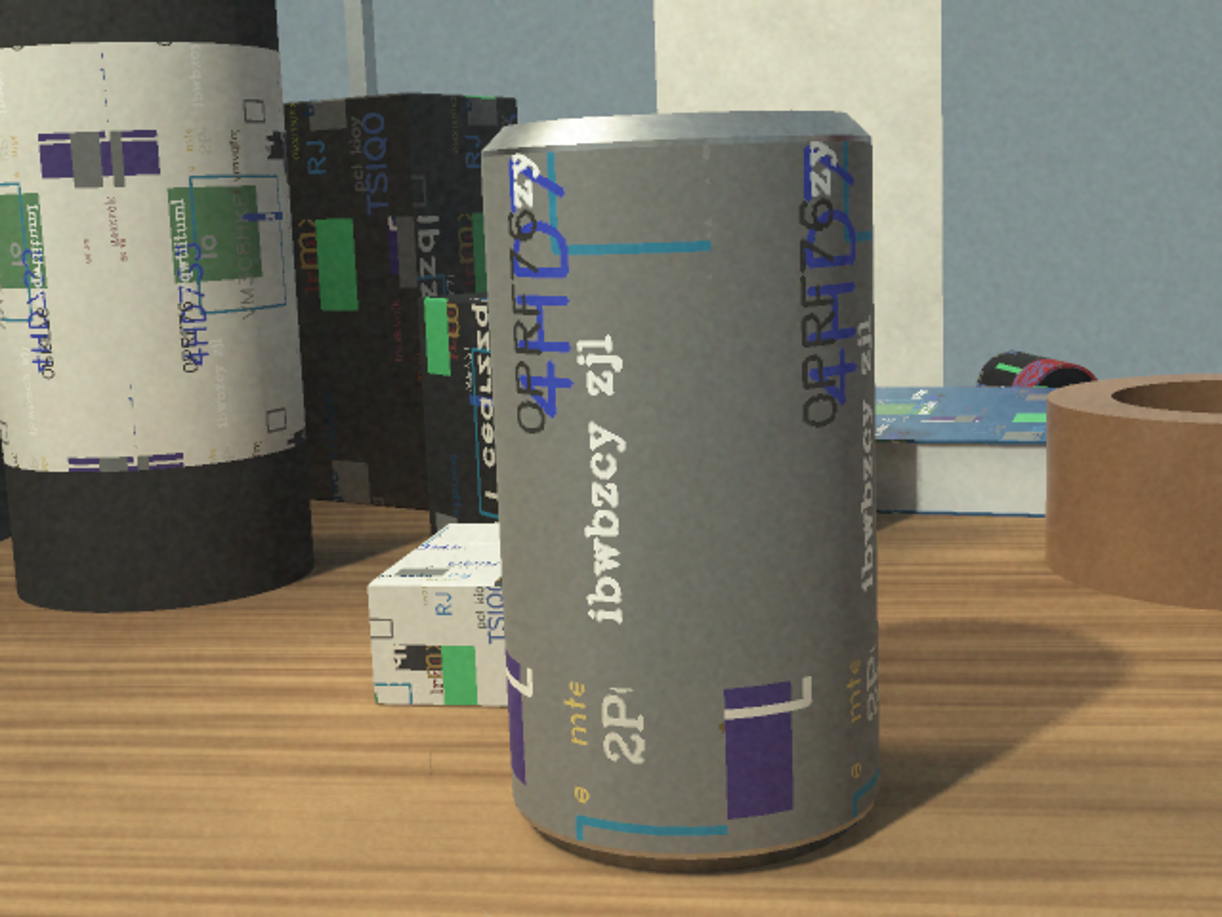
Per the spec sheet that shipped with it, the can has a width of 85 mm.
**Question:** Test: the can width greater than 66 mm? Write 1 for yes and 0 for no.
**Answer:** 1

